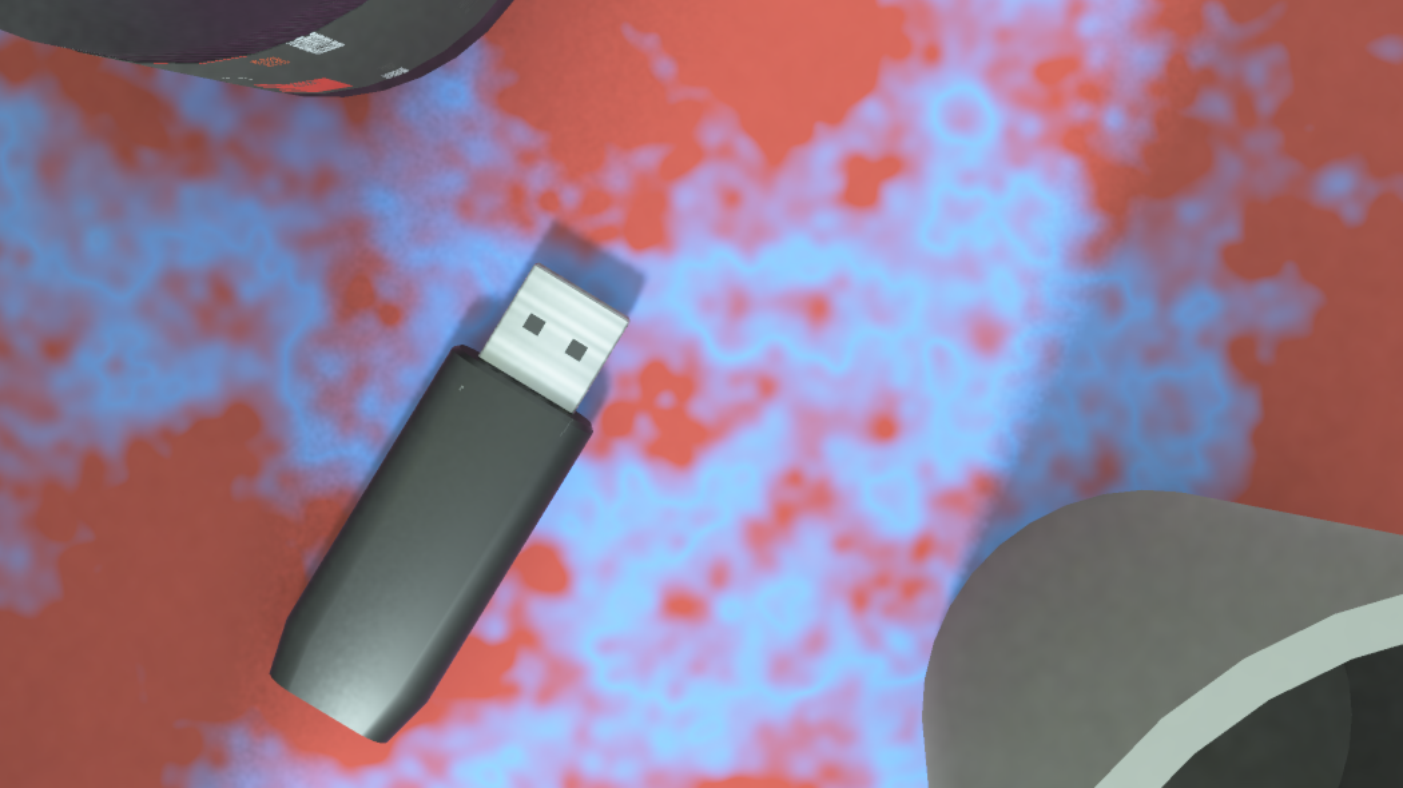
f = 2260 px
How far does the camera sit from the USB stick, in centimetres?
That's 24.1cm.
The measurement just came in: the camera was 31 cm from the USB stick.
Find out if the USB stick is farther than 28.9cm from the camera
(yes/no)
Yes
